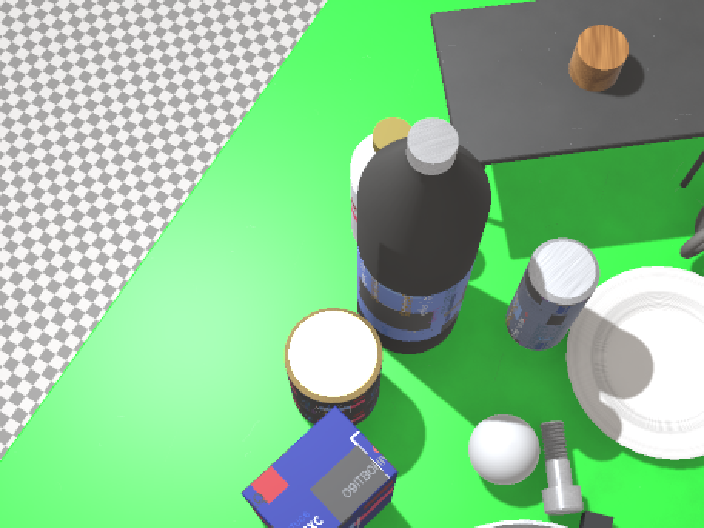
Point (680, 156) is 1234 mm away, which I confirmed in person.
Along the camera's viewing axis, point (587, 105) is 1063 mm out.
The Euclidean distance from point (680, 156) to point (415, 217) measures 519 mm.
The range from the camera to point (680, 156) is 1234 mm.
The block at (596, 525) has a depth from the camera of 1063 mm.
